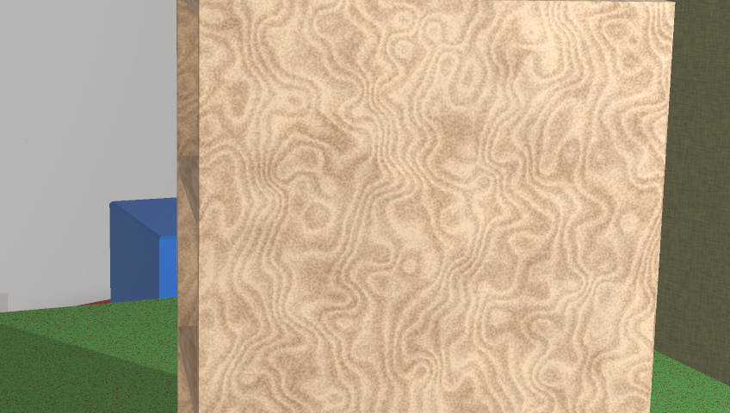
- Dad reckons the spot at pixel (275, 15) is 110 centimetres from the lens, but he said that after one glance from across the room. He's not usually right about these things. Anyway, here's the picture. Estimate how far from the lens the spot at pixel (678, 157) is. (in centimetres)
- ~392.7 cm.
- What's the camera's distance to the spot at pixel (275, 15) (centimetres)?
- ~98.9 cm.
